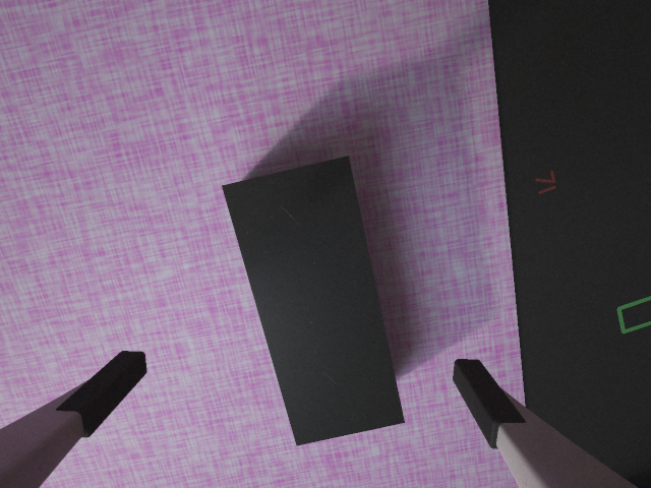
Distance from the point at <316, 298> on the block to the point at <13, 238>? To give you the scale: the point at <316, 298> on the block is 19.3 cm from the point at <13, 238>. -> 19.3 cm
